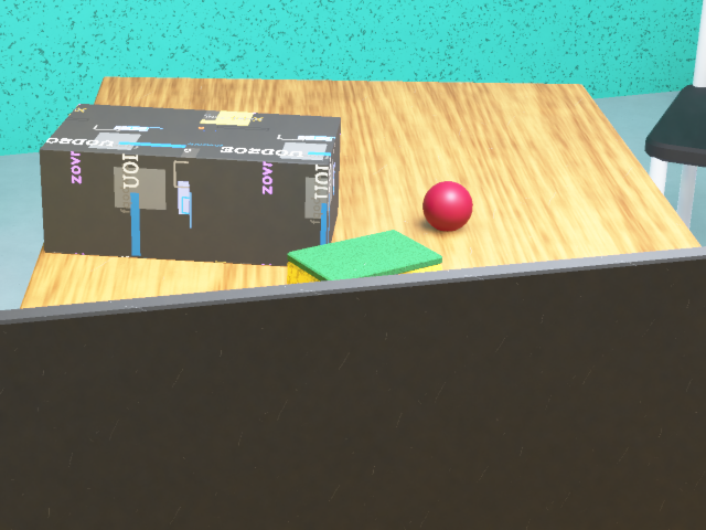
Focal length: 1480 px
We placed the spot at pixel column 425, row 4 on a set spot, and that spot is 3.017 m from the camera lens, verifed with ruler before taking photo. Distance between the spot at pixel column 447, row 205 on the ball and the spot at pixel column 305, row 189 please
0.101 m
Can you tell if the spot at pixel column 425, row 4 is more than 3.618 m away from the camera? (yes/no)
No
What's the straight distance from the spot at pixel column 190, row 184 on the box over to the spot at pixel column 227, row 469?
0.43 m
